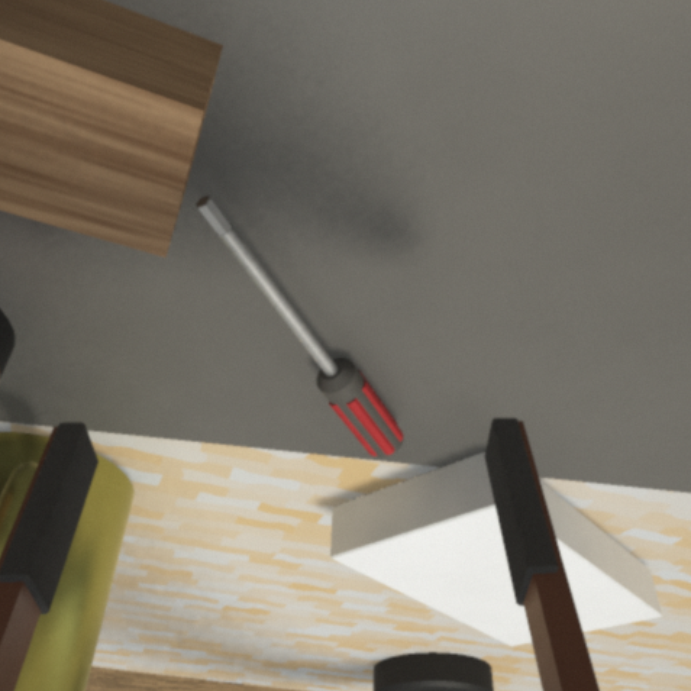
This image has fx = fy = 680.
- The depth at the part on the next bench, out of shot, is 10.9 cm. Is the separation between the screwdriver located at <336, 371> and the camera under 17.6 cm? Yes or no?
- no
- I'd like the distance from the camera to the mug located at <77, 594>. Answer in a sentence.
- The camera is 25.3 cm from the mug located at <77, 594>.
